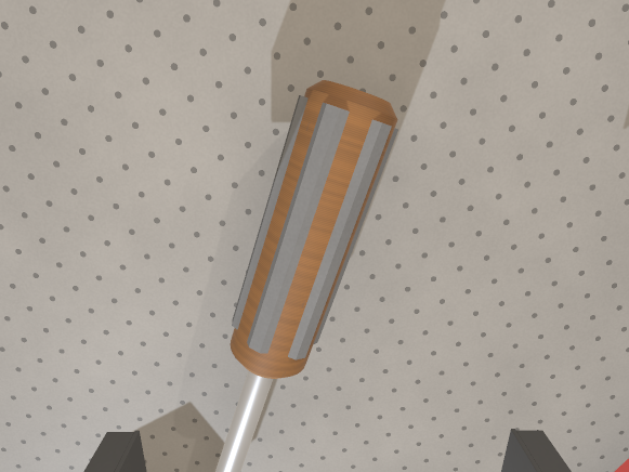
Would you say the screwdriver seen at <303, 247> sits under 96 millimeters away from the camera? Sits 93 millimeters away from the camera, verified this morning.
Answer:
Yes.
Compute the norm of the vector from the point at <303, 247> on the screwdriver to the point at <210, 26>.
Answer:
59 millimeters.
